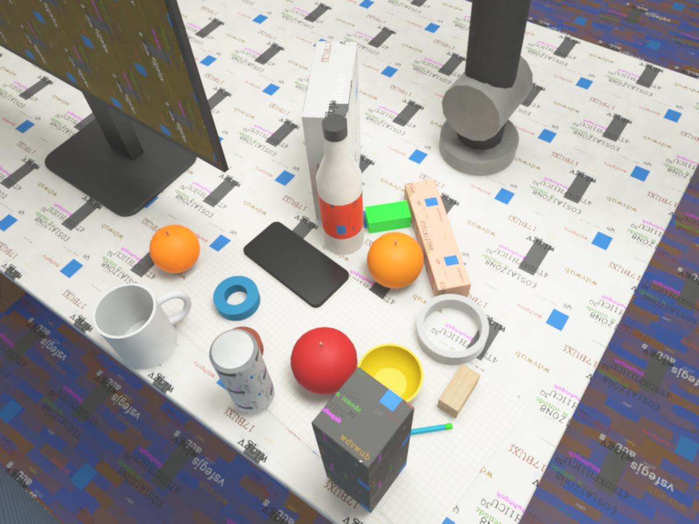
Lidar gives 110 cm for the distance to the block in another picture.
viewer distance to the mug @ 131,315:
78.9 cm
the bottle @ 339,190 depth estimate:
74.4 cm
